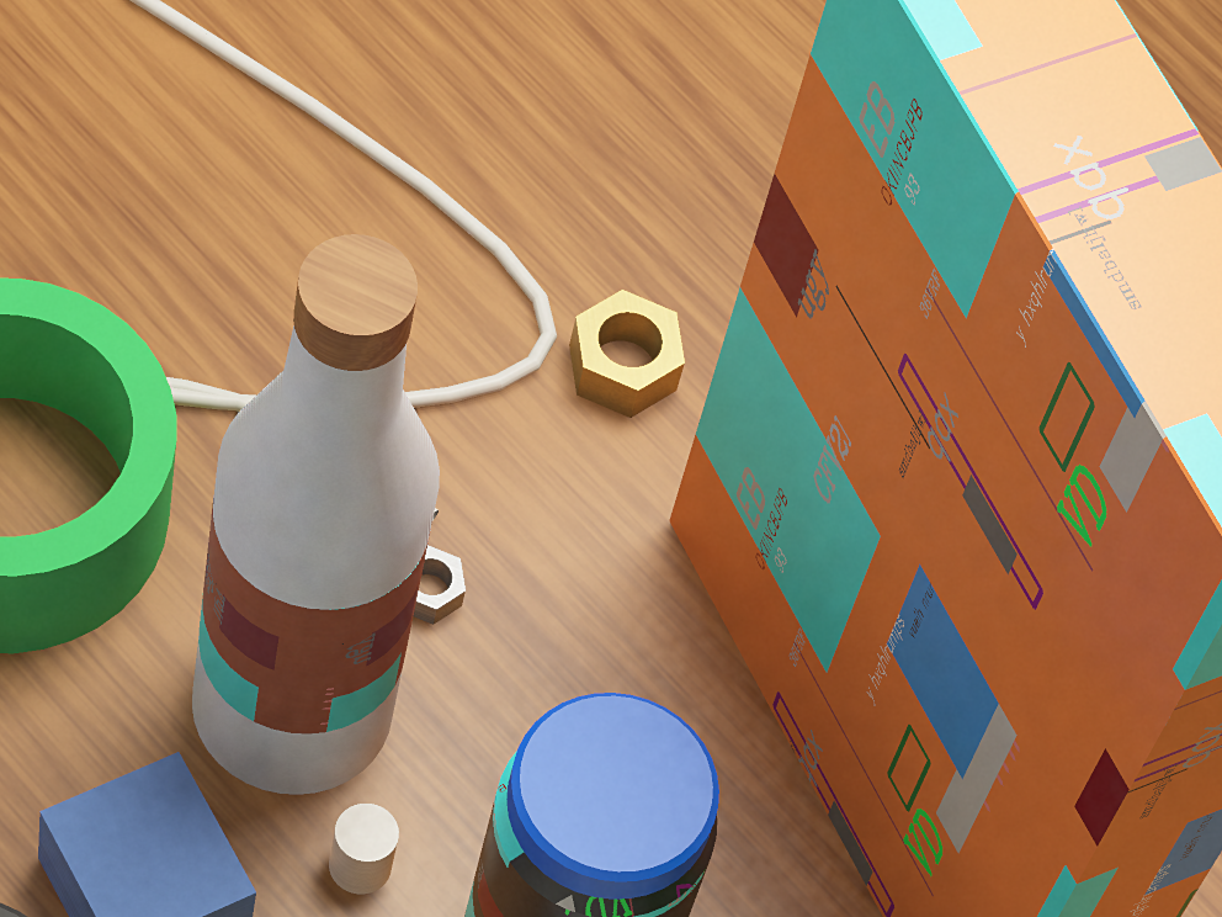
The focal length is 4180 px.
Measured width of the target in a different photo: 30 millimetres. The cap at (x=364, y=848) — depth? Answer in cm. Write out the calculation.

Real size ≈ 1.8 cm
Opposite edges: (333, 842), (393, 855)
Size in the image = √((393 − 333)² + (855 − 842)²) = 61 px
Depth = focal length × real size / size in the image = 4180 × 1.8 / 61 = 123.3 cm
